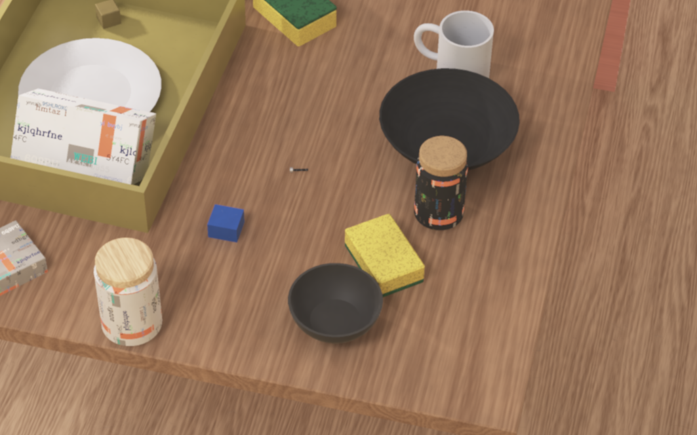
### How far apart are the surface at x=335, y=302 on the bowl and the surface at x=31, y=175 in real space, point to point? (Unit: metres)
0.41 m

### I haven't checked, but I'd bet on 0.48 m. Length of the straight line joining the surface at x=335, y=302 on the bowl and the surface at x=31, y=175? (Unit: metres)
0.41 m

